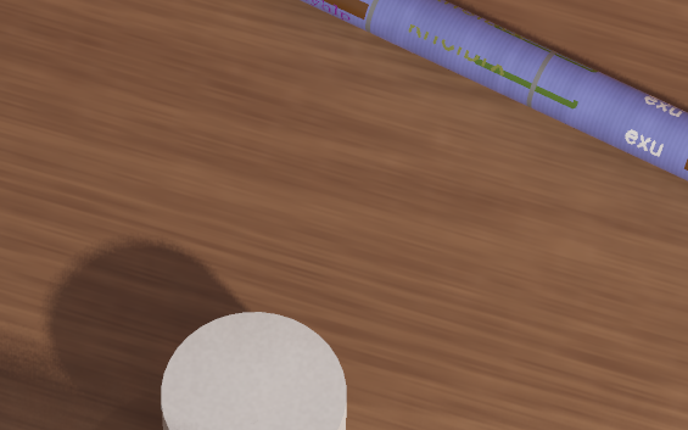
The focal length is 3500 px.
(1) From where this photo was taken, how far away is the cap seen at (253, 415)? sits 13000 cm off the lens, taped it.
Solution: About 46.5 cm, going by the photo. Is 13000 cm a typo?
